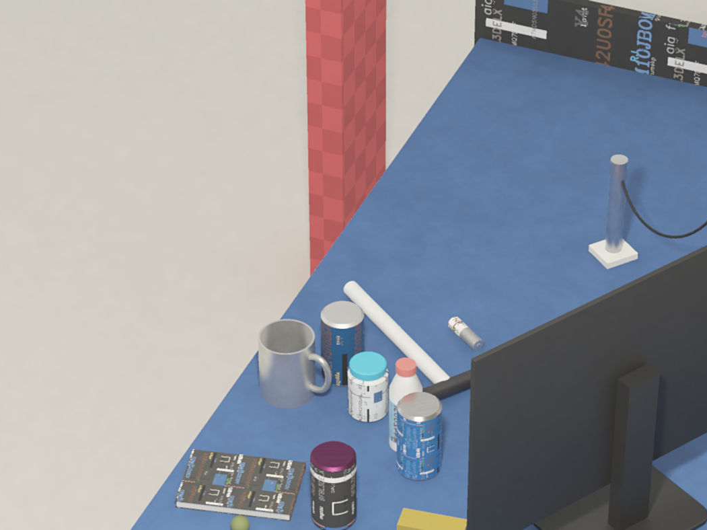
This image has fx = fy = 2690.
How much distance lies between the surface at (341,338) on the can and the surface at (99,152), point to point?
approx. 7 ft
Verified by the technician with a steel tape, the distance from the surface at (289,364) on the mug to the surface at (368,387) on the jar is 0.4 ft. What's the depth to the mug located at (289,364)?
approx. 12.9 ft
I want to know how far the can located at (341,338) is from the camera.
approx. 13 ft
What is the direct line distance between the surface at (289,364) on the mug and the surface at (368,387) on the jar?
0.4 ft
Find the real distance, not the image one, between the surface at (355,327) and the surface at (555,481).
approx. 1.5 ft
